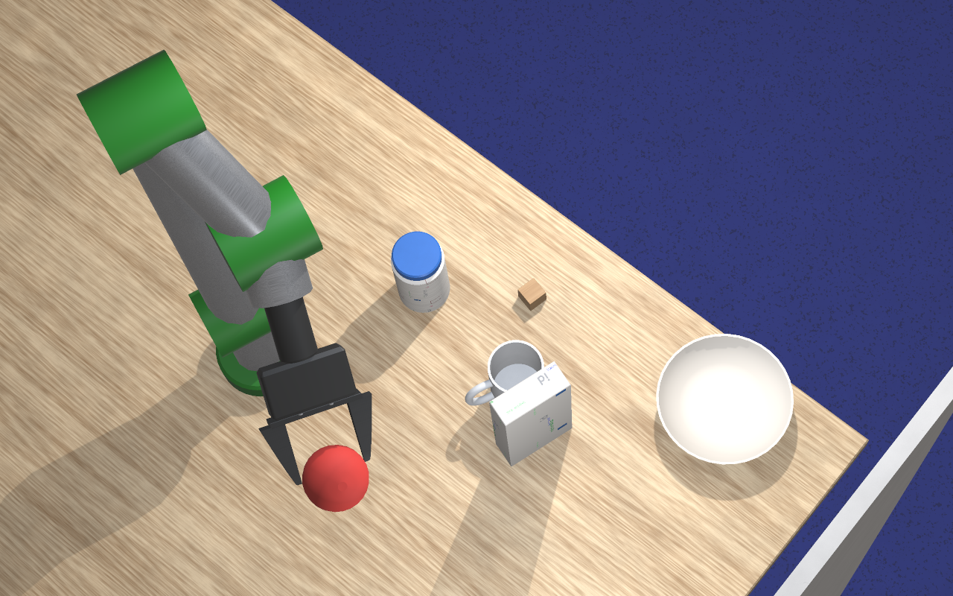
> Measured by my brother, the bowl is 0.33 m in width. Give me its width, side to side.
0.33 m
